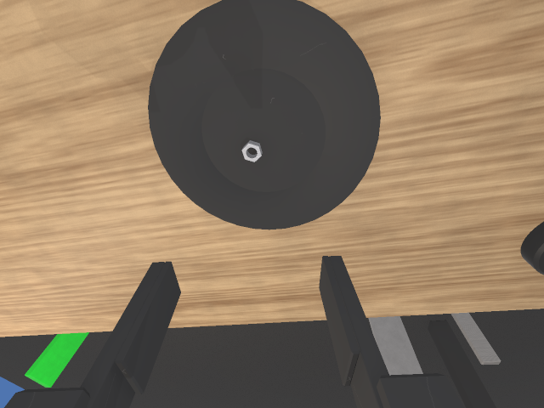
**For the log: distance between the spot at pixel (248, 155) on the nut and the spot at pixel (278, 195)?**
~5.4 cm

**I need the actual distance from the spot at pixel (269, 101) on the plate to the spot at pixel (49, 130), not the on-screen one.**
Just about 21.6 cm.

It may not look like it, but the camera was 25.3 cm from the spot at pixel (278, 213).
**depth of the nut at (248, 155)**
Depth: 22.1 cm.

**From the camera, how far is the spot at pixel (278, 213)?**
25.3 cm from the camera.

